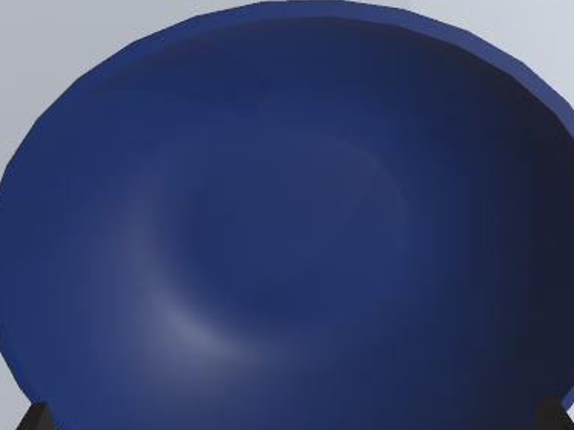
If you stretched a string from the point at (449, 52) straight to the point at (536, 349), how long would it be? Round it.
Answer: approx. 8 cm
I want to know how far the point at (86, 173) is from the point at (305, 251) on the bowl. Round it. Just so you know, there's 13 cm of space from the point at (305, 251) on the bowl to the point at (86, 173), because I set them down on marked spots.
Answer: 13 cm
